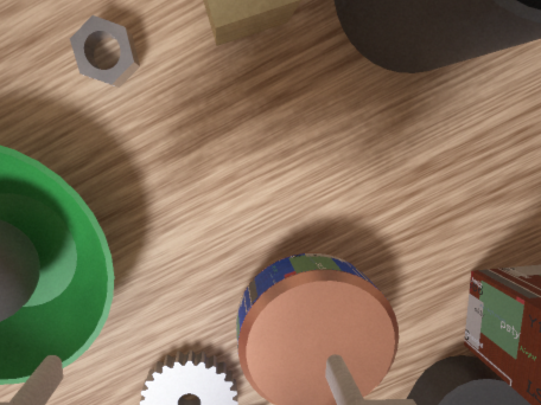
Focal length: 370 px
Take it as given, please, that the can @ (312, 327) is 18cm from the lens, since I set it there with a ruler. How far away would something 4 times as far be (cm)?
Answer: 72cm.
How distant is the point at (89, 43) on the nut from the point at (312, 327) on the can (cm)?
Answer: 17cm.
